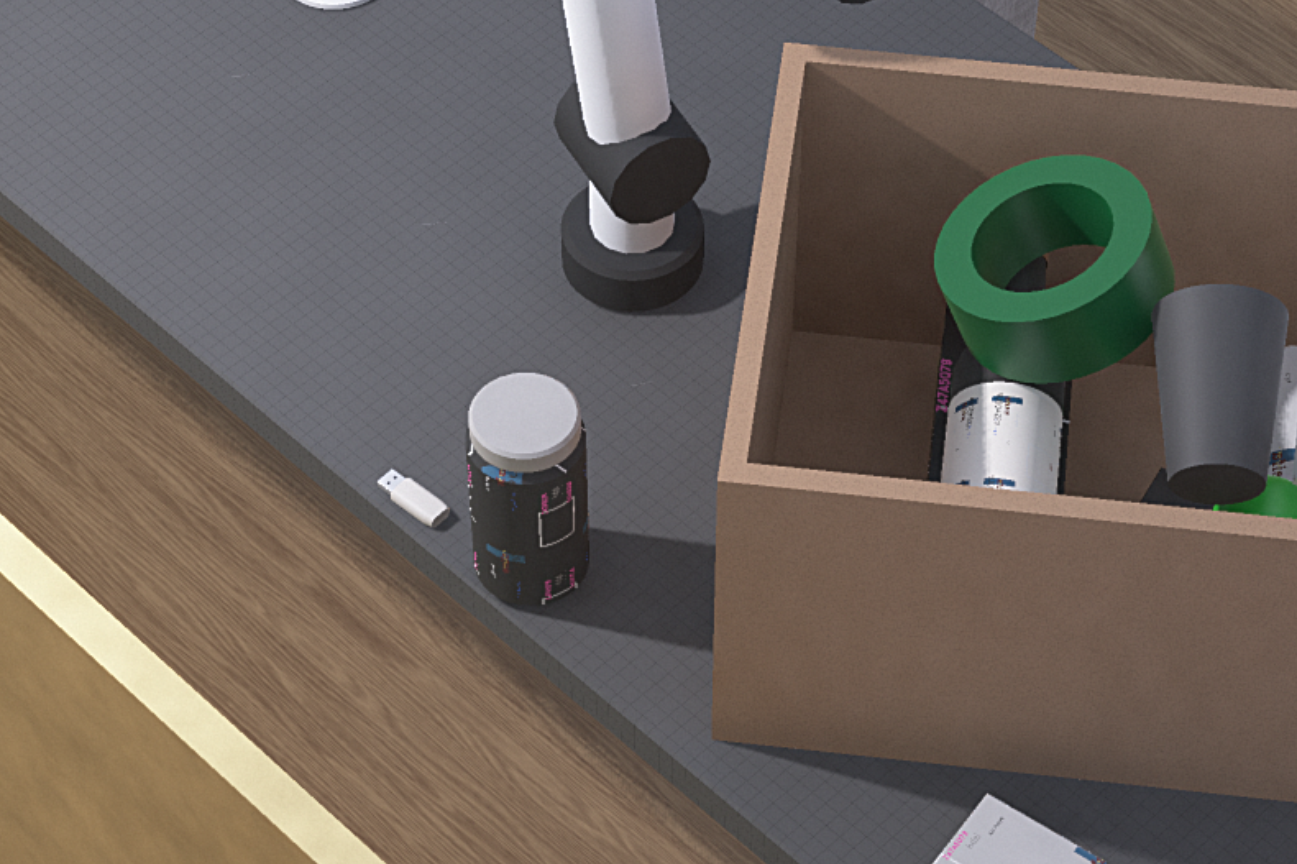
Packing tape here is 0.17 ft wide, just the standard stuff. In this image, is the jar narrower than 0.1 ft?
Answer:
No.
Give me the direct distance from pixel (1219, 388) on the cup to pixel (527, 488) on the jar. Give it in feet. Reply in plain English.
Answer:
roughly 1.2 ft
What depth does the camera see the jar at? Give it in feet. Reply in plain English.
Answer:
Approximately 5.6 ft.
